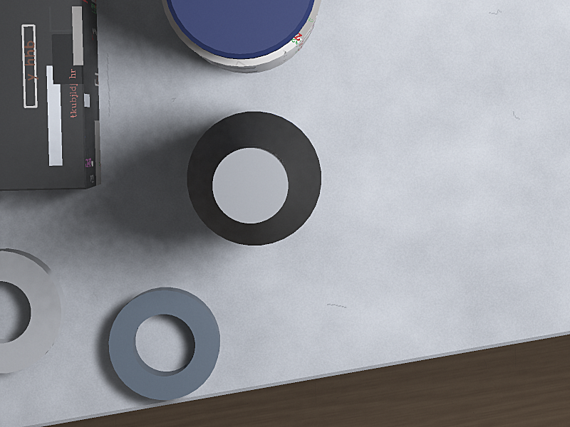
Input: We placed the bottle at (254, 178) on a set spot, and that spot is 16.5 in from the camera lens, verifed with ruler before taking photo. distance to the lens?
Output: The depth is 16.5 in.
